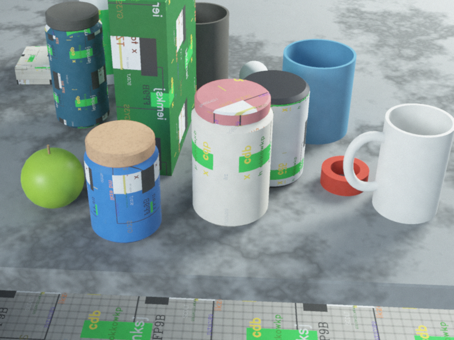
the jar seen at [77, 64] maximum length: 15.4 cm
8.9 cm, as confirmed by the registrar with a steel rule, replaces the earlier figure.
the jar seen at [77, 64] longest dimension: 8.9 cm
